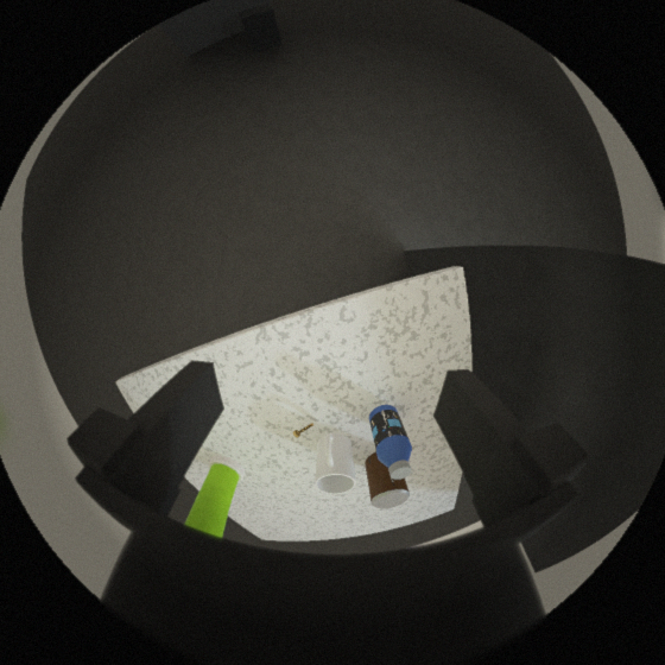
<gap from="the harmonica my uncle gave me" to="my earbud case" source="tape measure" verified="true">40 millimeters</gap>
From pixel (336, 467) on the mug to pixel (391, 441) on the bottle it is 101 millimeters.
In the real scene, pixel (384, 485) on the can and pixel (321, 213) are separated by 1075 millimeters, point to point.
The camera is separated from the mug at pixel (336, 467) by 309 millimeters.
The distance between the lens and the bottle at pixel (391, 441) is 284 millimeters.
